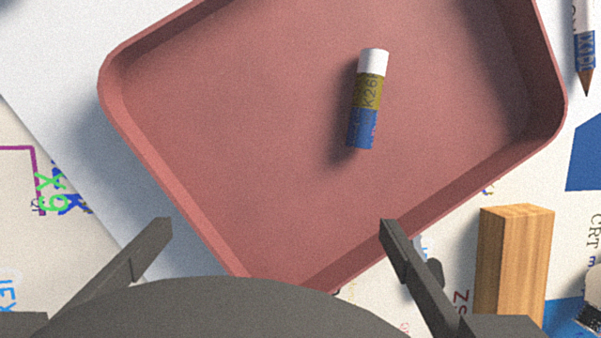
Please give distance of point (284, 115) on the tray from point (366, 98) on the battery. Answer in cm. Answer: It comes to 4.3 centimetres.
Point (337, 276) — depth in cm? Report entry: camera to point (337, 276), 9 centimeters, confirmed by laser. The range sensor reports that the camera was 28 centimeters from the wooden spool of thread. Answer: The answer is 9 centimetres.
